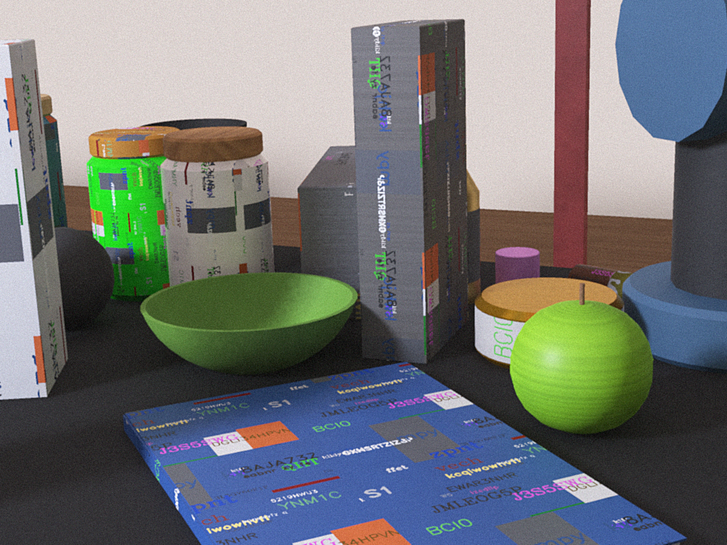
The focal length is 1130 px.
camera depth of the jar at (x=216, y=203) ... 0.72 metres
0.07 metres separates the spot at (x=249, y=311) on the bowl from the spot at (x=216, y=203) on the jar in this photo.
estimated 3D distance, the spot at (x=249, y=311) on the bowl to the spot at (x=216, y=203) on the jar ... 0.07 metres
